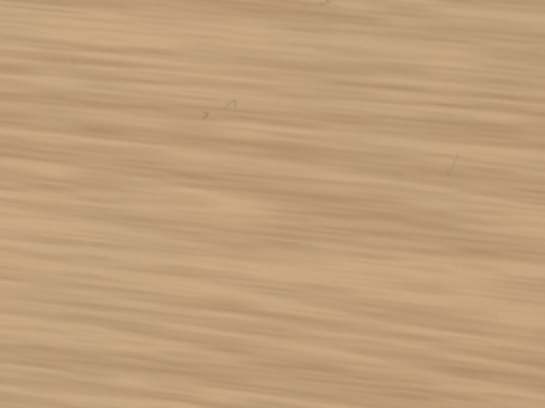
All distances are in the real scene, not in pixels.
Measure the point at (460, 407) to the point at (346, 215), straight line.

roughly 44 millimetres

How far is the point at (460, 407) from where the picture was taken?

195 millimetres or so.

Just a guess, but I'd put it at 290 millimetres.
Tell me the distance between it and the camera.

Its depth is about 195 millimetres.

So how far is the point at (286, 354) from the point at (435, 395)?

It's about 30 millimetres.

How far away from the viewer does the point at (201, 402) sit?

Maybe 200 millimetres.

